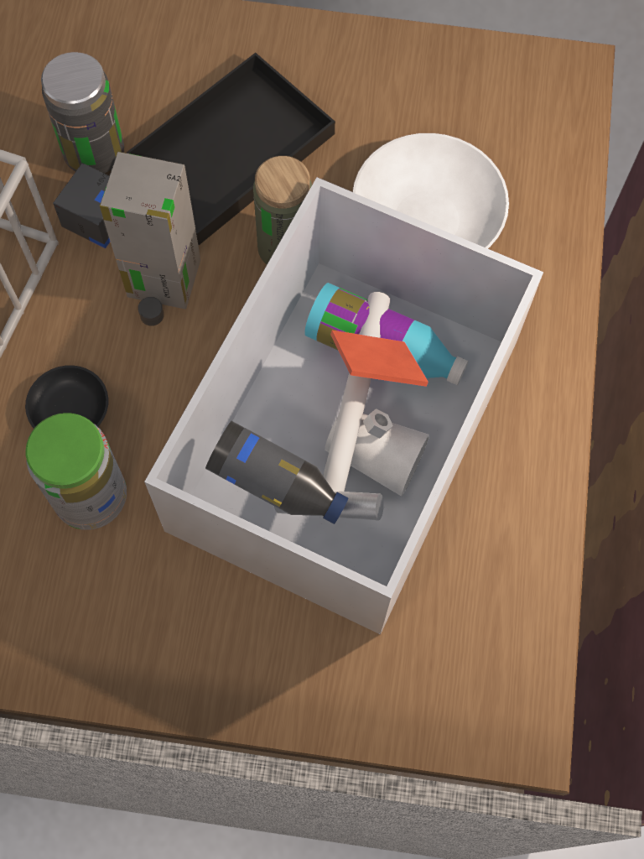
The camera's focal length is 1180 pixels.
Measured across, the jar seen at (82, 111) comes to 7cm.
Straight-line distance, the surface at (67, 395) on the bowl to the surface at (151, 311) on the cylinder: 14cm.
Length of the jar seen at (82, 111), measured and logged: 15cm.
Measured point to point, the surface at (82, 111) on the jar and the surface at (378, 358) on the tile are 44cm apart.
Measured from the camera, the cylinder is 135cm away.
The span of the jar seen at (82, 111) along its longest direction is 15cm.
